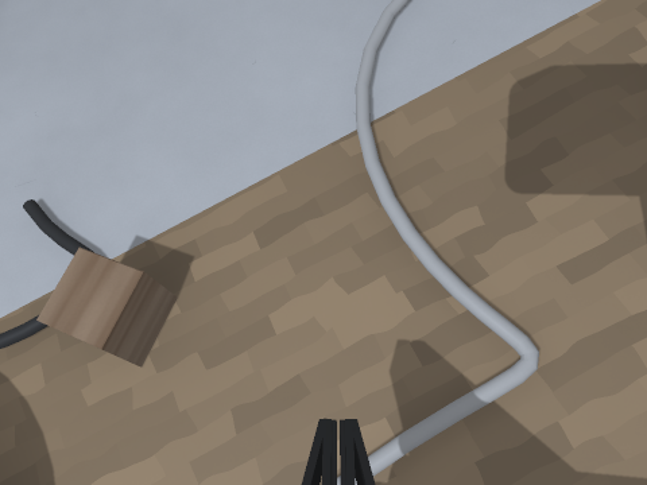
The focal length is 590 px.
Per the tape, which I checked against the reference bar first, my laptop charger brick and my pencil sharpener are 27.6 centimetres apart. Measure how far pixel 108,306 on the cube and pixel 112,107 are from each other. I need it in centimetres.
The Euclidean distance from pixel 108,306 on the cube to pixel 112,107 measures 11.4 centimetres.
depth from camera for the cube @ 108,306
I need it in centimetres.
The camera is separated from the cube @ 108,306 by 19.2 centimetres.
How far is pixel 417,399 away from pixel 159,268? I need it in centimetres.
Taking depth into account, pixel 417,399 and pixel 159,268 are 10.8 centimetres apart.
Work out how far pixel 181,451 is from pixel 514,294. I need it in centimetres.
Between pixel 181,451 and pixel 514,294, the distance is 12.3 centimetres.
